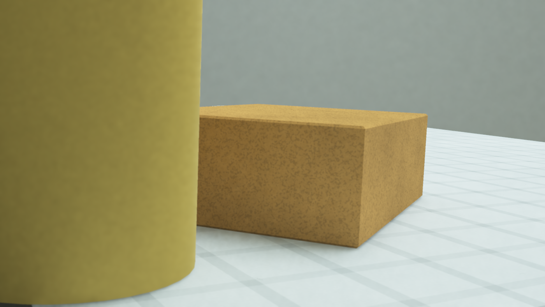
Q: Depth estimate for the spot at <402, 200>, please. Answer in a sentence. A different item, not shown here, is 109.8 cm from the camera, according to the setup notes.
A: Relative to the camera, the spot at <402, 200> sits at a depth of 26.6 cm.
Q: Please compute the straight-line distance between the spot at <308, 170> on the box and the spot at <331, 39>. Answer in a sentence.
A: The segment joining the spot at <308, 170> on the box and the spot at <331, 39> has a length of 324.1 cm.
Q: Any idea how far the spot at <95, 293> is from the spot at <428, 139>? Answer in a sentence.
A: The spot at <95, 293> and the spot at <428, 139> are 50.8 cm apart.
